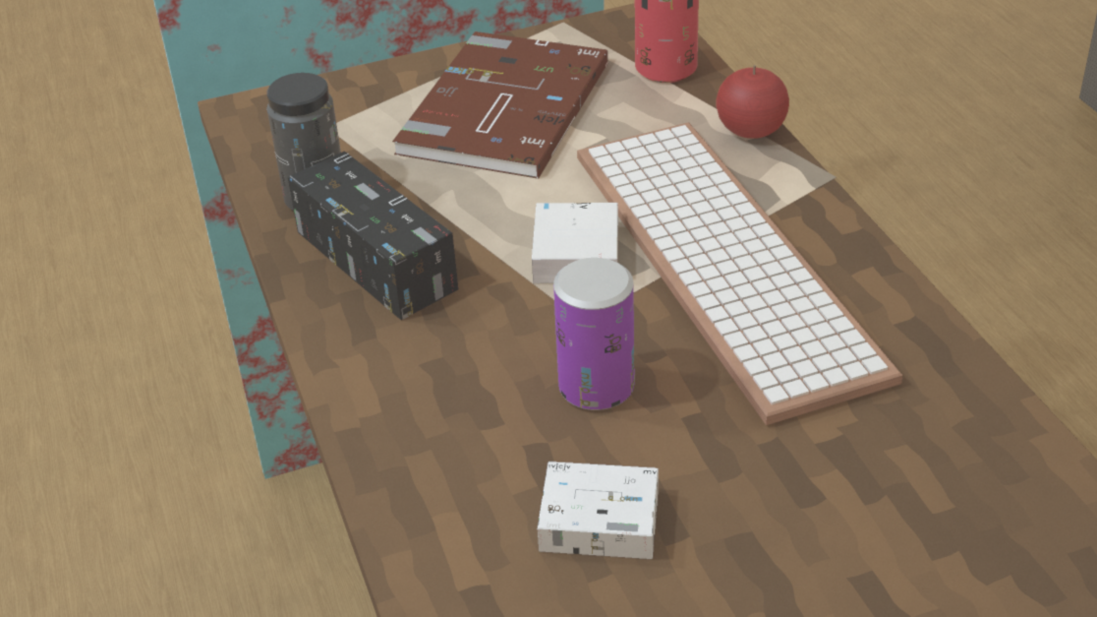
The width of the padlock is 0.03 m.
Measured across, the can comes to 0.06 m.
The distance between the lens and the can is 1.22 m.
